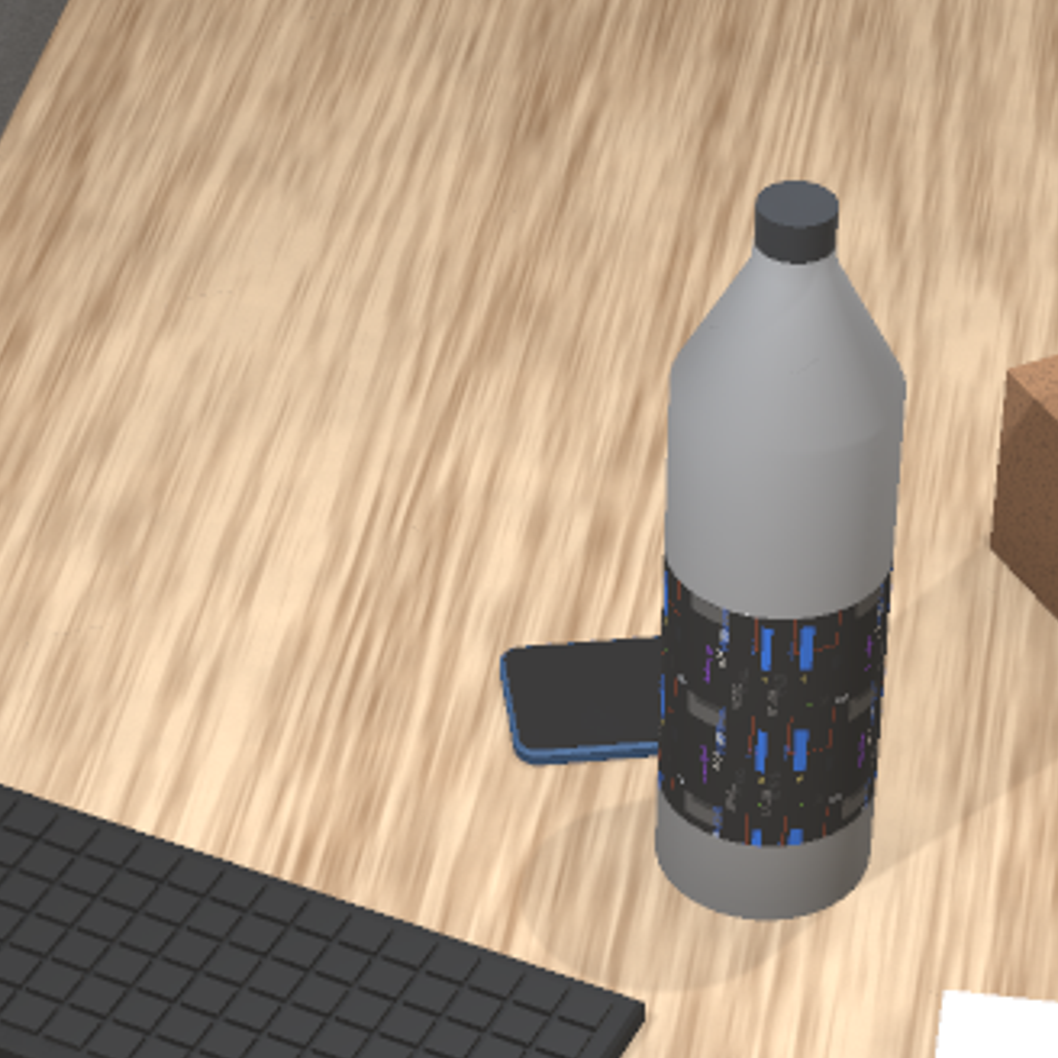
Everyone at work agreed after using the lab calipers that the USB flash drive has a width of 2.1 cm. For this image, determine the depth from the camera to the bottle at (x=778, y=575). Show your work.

True size ≈ 8.5 cm
Opposite edges: (667, 546), (892, 553)
Size in pixels = √((892 - 667)² + (553 - 546)²) = 225 px
Focal length ≈ 4150 px
Distance from the camera = focal length × true size / size in pixels = 4150 × 8.5 / 225 = 156.8 cm
